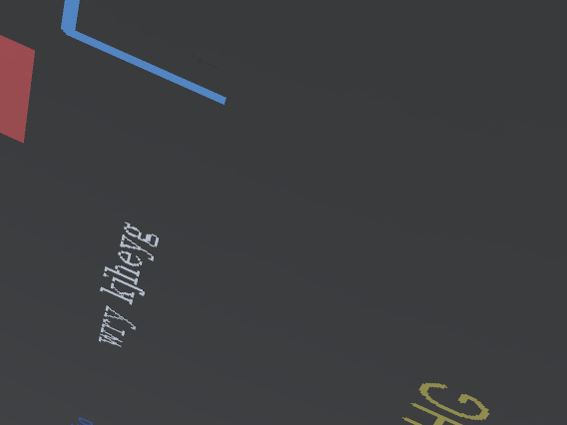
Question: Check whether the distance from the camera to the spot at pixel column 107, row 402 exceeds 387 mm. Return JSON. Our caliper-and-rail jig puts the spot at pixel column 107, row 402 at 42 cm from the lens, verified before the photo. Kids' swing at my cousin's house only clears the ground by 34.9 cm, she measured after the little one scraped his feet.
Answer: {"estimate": true}

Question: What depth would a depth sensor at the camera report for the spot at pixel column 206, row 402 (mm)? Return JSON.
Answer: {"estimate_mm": 402}

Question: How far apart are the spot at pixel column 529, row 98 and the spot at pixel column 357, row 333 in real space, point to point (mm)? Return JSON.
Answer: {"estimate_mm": 82}

